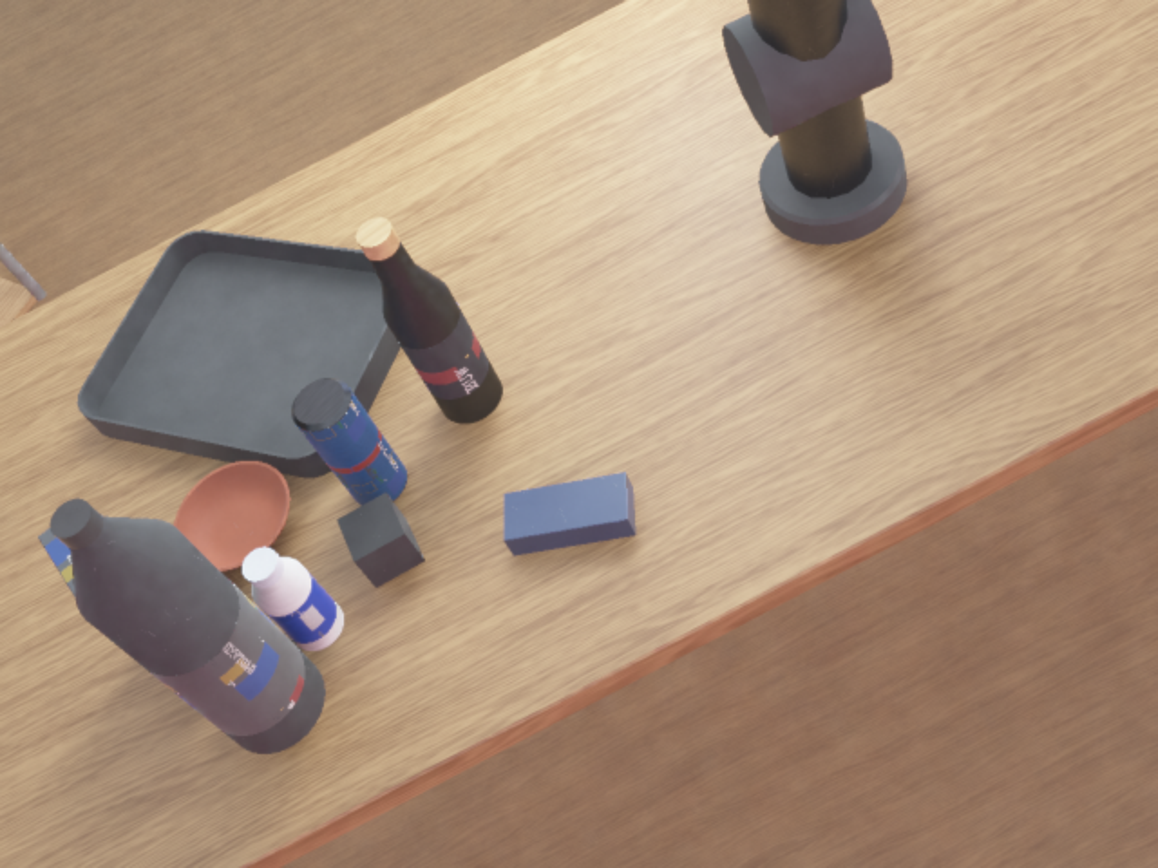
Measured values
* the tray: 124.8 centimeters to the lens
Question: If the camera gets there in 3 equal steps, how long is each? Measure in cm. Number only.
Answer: 41.6

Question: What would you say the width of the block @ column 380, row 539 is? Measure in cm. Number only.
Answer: 4.5

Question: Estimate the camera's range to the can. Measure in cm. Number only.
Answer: 104.6

